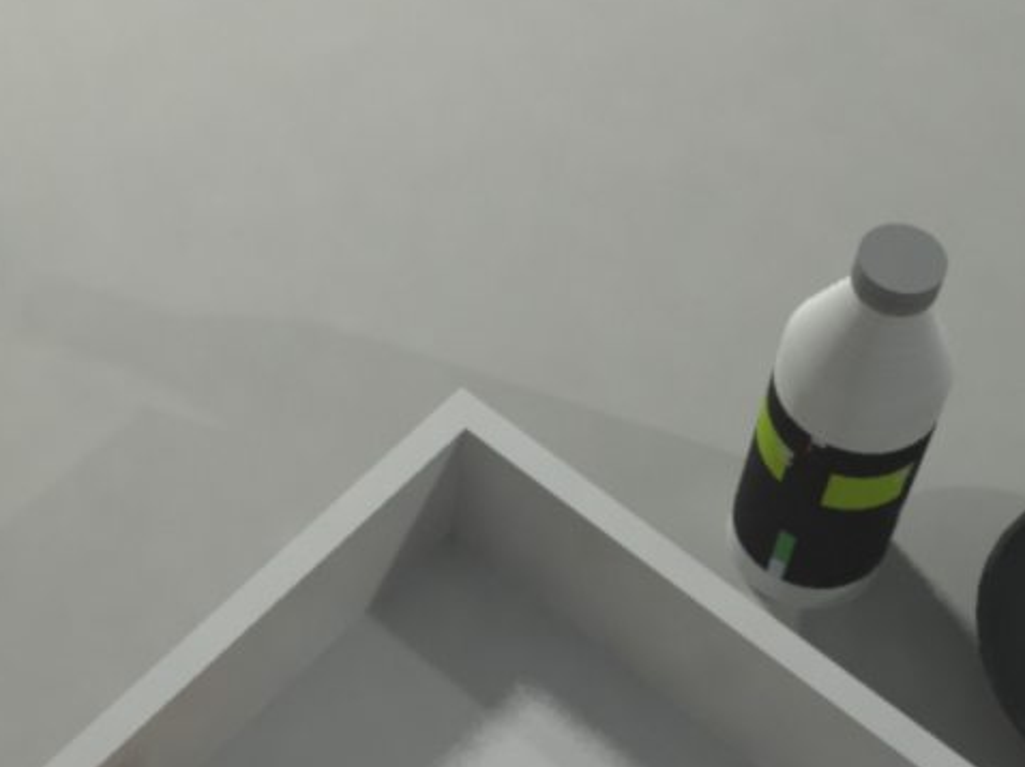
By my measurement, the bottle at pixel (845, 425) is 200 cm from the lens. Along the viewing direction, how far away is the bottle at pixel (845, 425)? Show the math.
Depth ≈ 200.0 cm (from the question)
Answer: 200.0 cm
